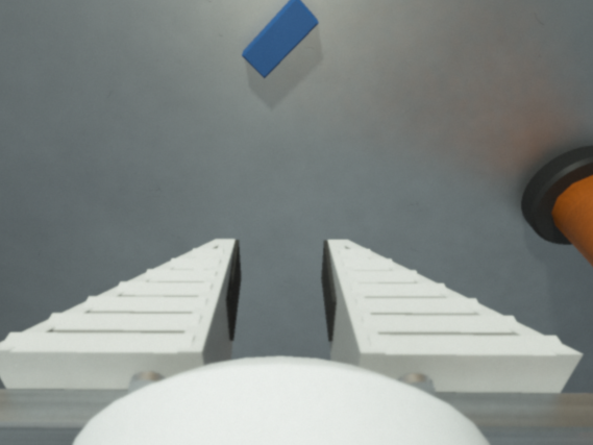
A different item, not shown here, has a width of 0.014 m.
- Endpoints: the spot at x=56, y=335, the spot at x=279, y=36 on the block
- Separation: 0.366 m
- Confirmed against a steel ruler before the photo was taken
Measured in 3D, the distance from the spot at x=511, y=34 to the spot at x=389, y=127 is 0.143 m.
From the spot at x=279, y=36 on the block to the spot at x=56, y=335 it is 0.366 m.
